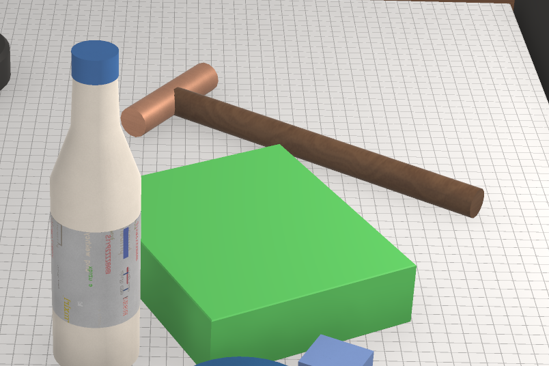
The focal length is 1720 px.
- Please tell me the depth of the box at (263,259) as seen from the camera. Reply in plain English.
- In camera coordinates, the box at (263,259) has a depth of 1215 mm.
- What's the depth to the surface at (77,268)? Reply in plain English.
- Relative to the camera, the surface at (77,268) sits at a depth of 1127 mm.
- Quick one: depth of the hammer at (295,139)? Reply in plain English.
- The distance between the lens and the hammer at (295,139) is 1432 mm.
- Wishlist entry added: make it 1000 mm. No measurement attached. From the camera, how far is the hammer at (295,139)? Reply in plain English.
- The hammer at (295,139) is at a depth of 1432 mm.
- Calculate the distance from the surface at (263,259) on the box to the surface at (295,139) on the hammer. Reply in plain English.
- Measured point to point, the surface at (263,259) on the box and the surface at (295,139) on the hammer are 235 mm apart.
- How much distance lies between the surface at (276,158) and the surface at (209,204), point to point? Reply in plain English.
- From the surface at (276,158) to the surface at (209,204) it is 90 mm.
